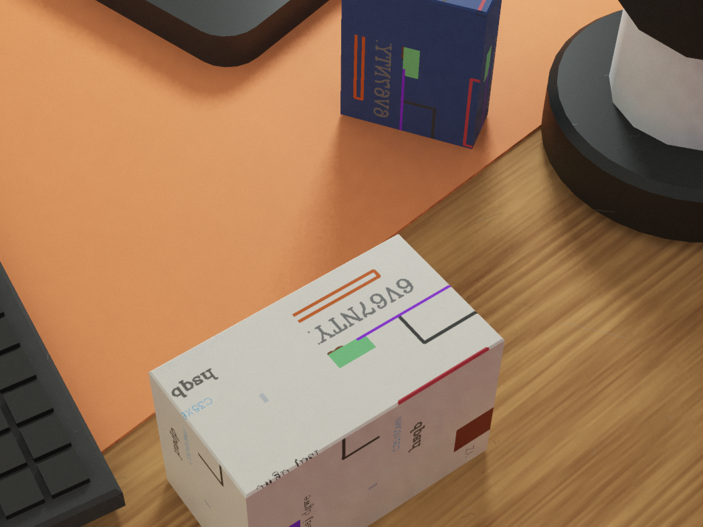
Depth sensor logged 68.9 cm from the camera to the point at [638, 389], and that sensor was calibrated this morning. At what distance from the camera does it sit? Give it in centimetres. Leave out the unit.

68.9

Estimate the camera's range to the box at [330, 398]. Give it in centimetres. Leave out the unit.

57.4

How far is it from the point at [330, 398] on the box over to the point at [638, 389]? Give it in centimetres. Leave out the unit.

19

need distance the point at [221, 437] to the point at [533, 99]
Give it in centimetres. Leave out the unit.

34.9

